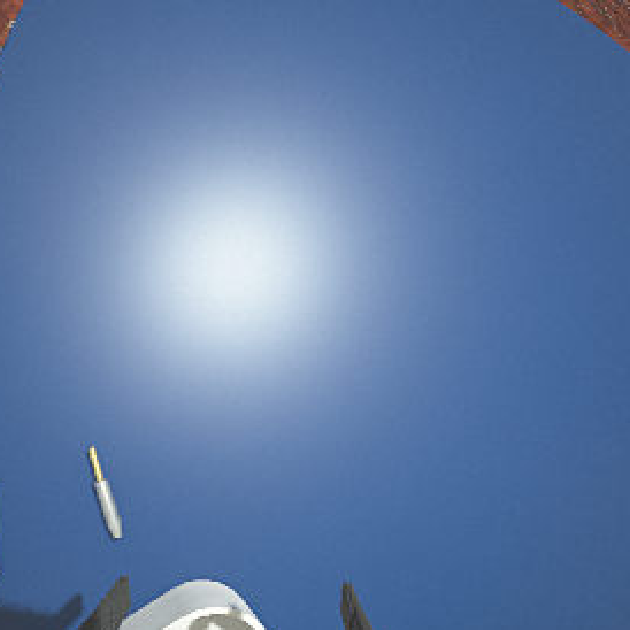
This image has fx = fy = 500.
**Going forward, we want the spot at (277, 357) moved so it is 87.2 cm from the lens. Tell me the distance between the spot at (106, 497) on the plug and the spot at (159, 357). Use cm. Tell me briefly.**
They're about 8.1 centimeters apart.

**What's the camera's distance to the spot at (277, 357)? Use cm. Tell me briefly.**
Maybe 28.7 centimeters.

